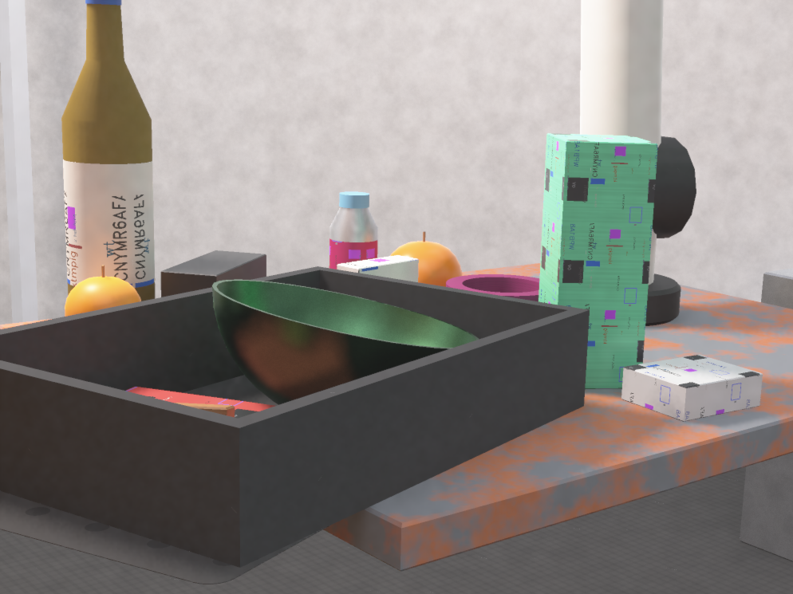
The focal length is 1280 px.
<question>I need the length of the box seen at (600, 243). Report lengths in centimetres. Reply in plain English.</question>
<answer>Somewhere around 20.1 centimeters.</answer>
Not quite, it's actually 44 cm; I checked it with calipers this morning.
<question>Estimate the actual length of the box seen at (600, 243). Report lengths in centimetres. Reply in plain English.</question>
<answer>44 centimeters end to end.</answer>
